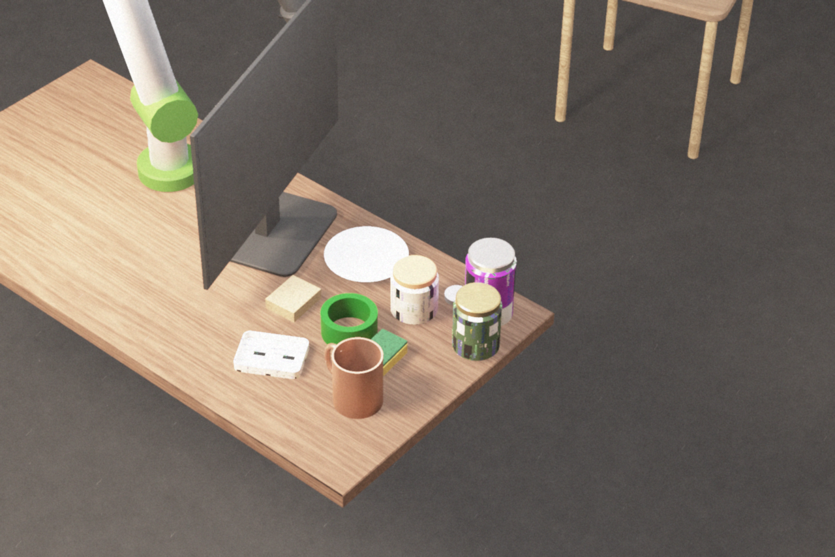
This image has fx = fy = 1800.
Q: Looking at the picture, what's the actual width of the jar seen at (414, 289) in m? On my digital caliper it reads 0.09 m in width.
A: 0.09 m
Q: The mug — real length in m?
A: It's 0.15 m long.
